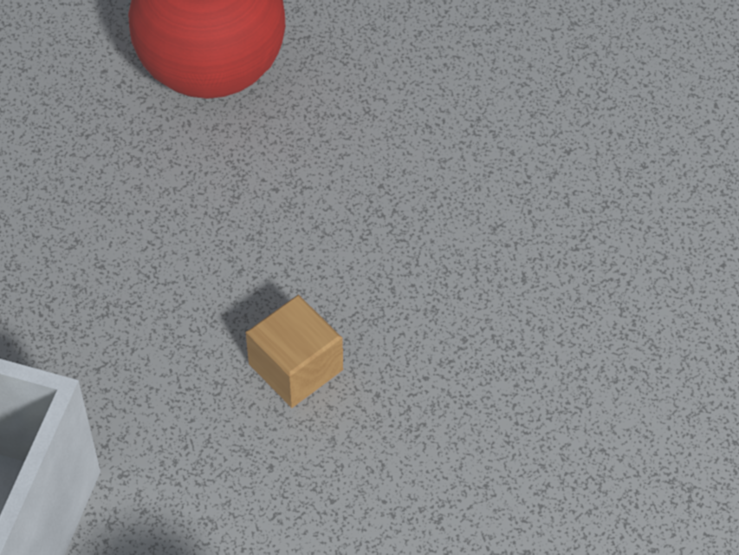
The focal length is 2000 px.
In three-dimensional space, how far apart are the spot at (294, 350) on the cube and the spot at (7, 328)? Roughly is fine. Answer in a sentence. The direct distance between the spot at (294, 350) on the cube and the spot at (7, 328) works out to 13 cm.
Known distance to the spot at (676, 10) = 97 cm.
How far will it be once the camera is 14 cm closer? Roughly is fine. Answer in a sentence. That comes to 83 cm.
